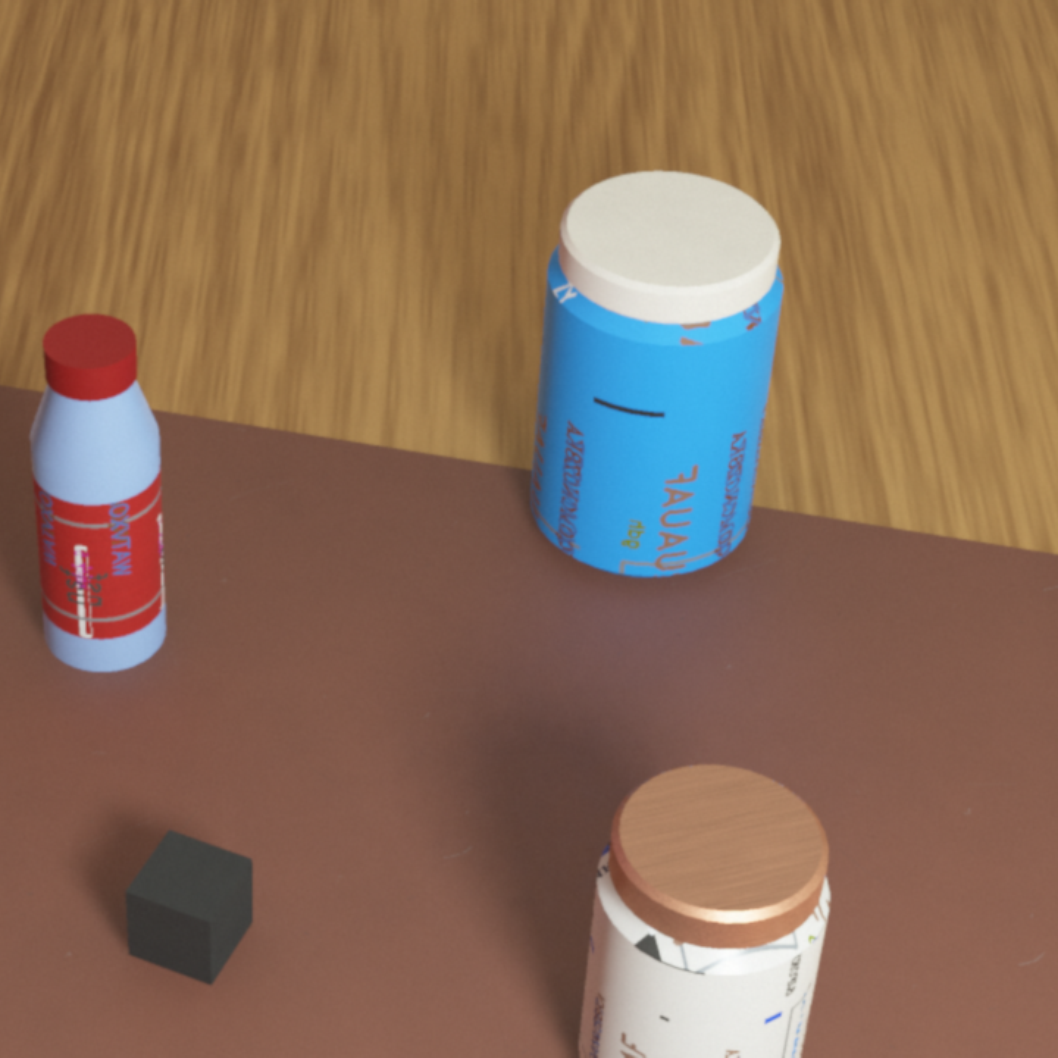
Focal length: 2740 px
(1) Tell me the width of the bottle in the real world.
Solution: Approximately 4 cm
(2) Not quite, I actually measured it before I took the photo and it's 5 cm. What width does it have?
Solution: 5 cm
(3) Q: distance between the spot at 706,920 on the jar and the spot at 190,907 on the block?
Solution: Approximately 20 cm
